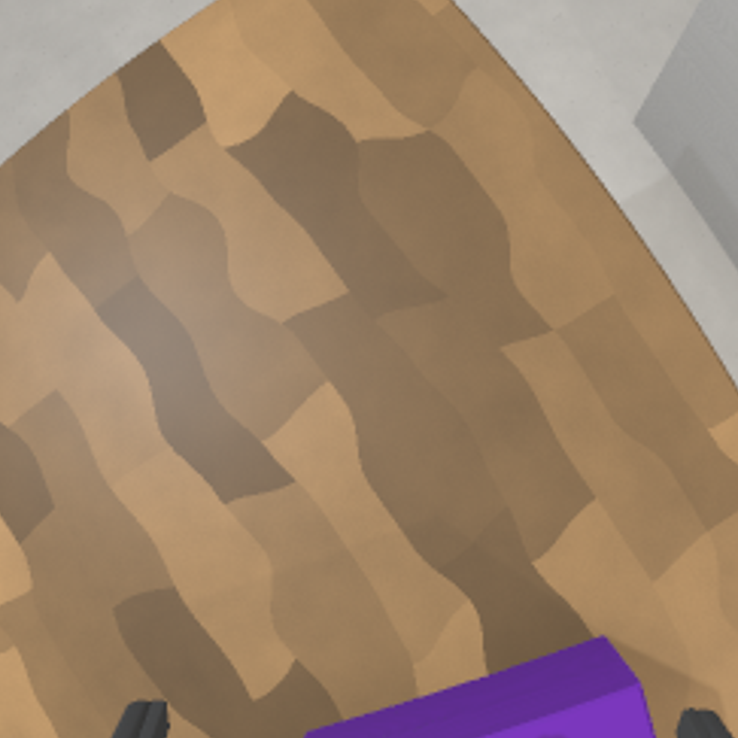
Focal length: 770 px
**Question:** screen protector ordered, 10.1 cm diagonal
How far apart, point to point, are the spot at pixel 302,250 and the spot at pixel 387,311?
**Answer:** Roughly 3.9 cm in a straight line.

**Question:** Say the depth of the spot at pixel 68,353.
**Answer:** 29.1 cm, roughly.

